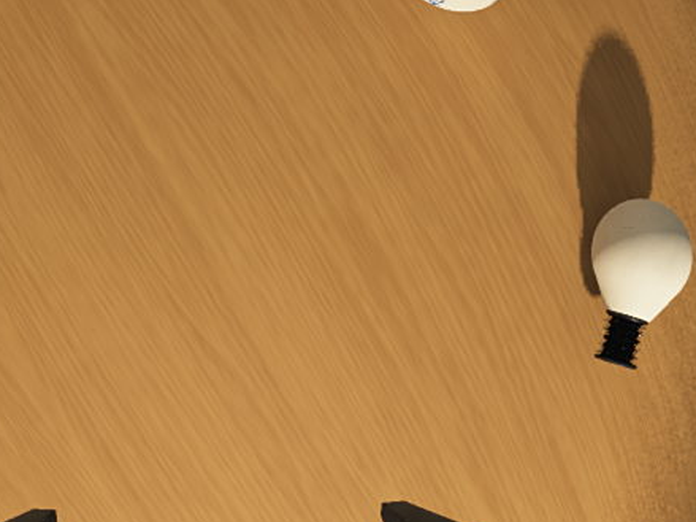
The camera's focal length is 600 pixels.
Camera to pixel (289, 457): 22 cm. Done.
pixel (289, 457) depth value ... 22 cm
